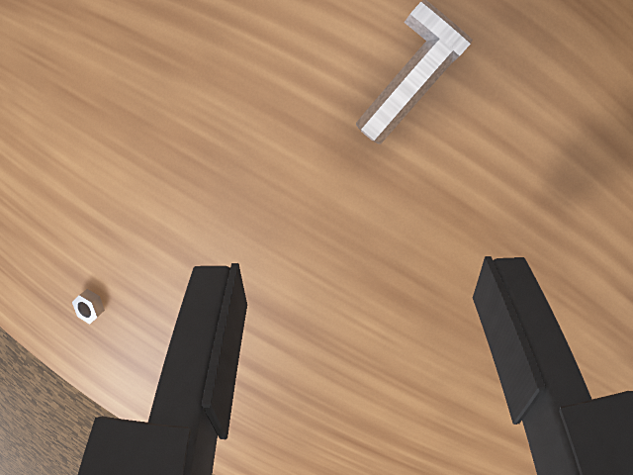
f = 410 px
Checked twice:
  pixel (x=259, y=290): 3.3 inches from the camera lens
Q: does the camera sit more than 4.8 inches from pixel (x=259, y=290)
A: No.
